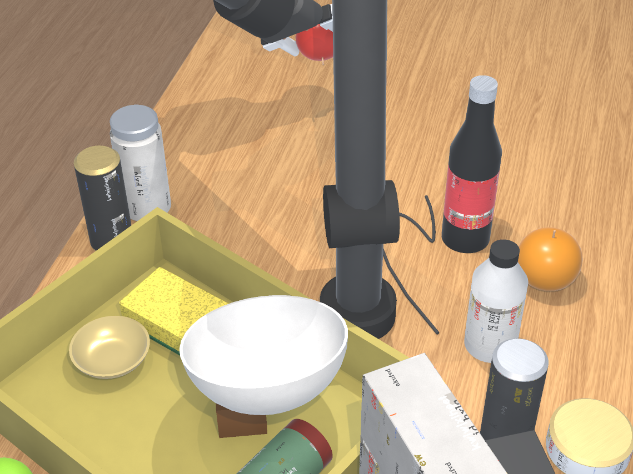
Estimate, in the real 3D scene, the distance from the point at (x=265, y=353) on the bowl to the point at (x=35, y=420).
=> Roughly 0.241 m
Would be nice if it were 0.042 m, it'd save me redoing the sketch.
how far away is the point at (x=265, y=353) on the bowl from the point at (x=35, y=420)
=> Roughly 0.241 m
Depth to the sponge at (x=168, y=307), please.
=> Roughly 1.205 m
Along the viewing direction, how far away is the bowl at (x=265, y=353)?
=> Roughly 1.132 m
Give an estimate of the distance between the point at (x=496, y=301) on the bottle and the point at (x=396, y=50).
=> Roughly 0.627 m
